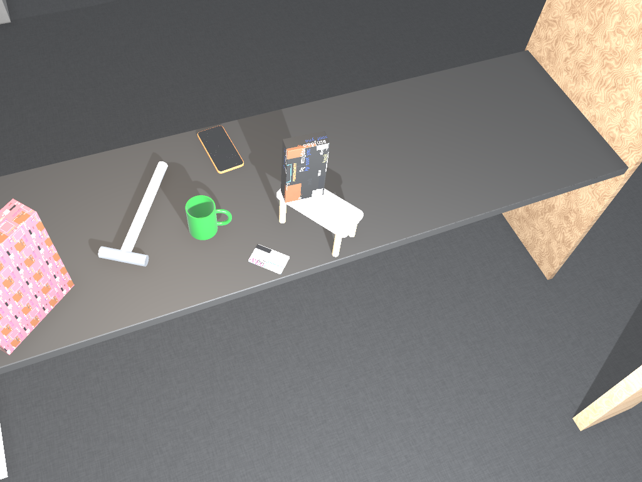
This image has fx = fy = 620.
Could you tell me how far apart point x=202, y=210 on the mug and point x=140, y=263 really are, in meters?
0.2
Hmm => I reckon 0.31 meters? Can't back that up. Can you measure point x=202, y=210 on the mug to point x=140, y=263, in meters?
0.2
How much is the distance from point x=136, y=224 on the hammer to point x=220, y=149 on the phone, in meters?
0.32
